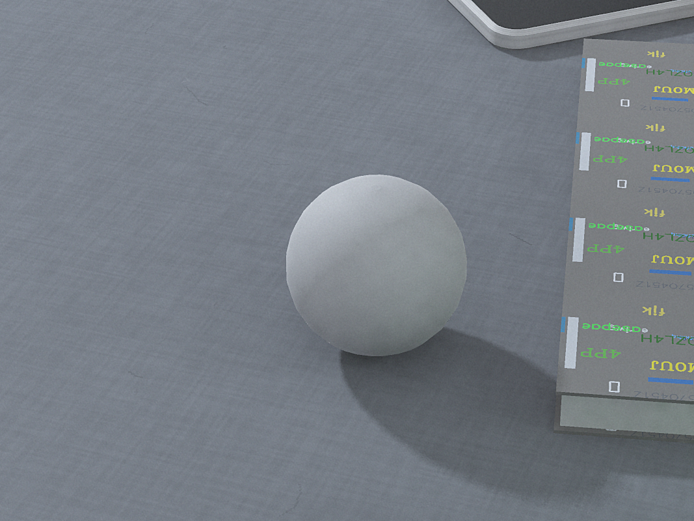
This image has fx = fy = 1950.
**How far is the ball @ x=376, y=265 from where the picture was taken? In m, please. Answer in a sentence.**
The ball @ x=376, y=265 sits 0.497 meters from the camera.

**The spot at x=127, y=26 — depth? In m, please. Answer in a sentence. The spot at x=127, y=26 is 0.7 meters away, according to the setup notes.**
The camera is separated from the spot at x=127, y=26 by 0.7 meters.

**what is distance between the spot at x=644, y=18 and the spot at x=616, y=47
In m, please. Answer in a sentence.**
A string stretched from the spot at x=644, y=18 to the spot at x=616, y=47 would measure 0.044 meters.

